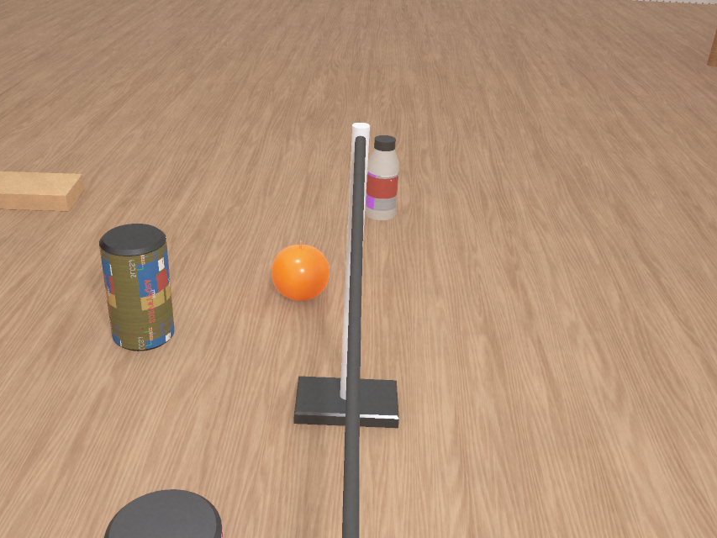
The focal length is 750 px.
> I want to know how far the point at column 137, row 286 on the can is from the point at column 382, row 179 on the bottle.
Just about 16.9 inches.
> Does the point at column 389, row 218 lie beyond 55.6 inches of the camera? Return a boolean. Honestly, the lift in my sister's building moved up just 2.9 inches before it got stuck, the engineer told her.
false
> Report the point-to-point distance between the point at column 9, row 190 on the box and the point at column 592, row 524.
Approximately 34.6 inches.
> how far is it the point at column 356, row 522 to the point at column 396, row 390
They're about 13.9 inches apart.
